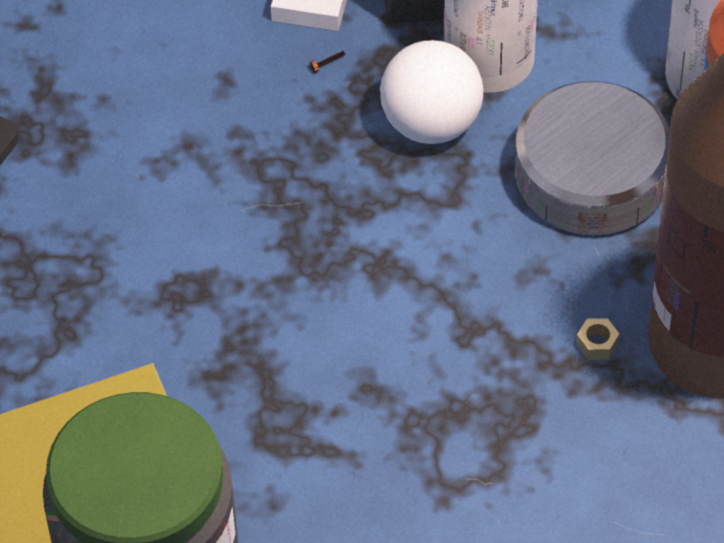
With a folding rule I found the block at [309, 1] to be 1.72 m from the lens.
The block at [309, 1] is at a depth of 1.72 m.
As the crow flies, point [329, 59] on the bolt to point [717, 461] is 0.33 m.
